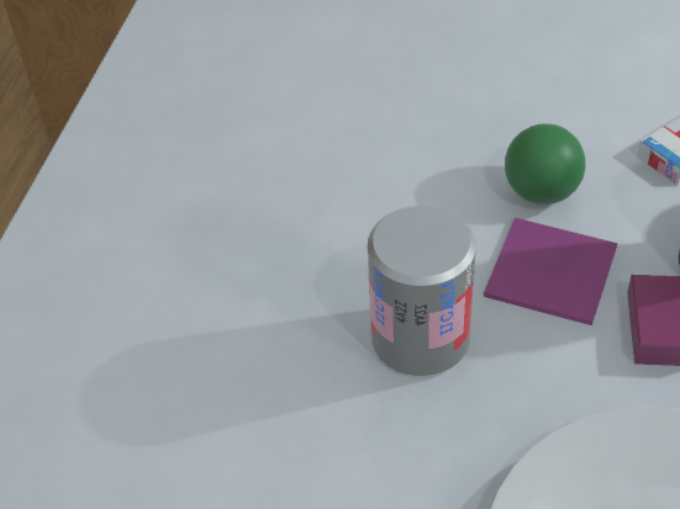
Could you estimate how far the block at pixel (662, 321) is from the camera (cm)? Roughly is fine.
80 centimeters
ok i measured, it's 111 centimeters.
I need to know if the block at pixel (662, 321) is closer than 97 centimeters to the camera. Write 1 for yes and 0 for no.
0
